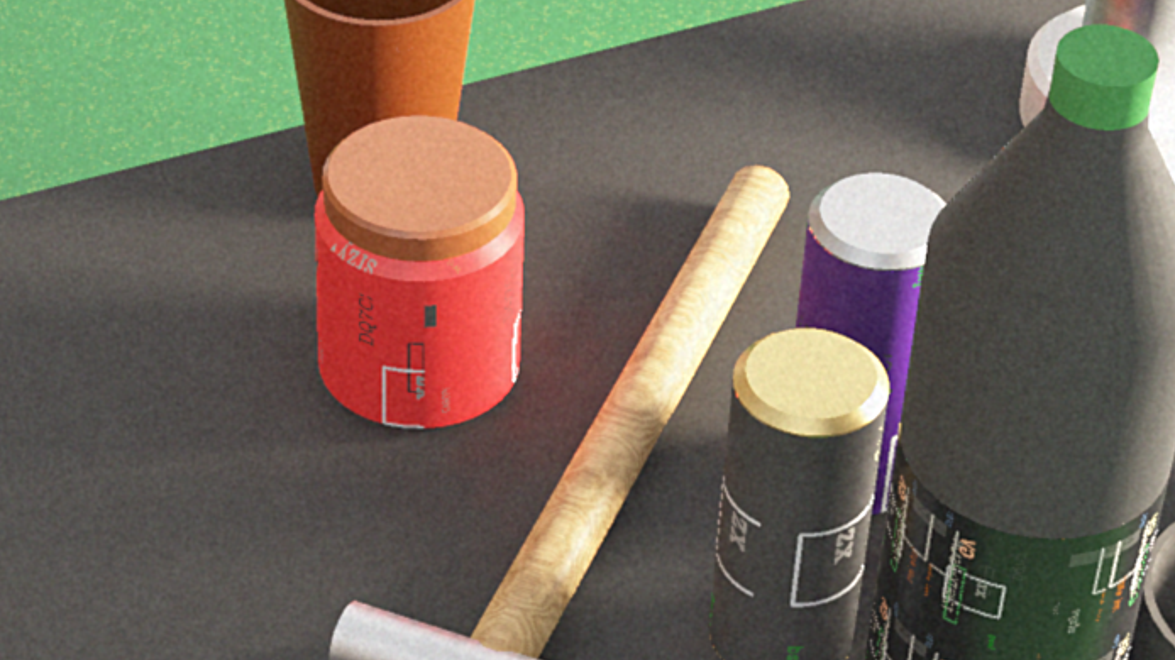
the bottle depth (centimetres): 95.6
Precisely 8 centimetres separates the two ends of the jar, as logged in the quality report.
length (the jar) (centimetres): 8
